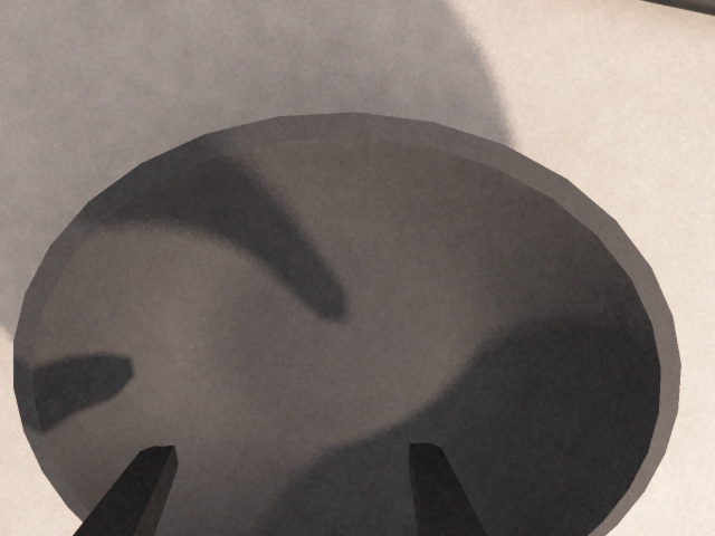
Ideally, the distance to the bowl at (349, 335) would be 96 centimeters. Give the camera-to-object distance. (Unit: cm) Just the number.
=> 11
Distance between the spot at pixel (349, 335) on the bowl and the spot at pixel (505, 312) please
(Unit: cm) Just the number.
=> 3
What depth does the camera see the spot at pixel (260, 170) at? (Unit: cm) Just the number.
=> 8
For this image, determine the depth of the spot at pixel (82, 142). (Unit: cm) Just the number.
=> 9
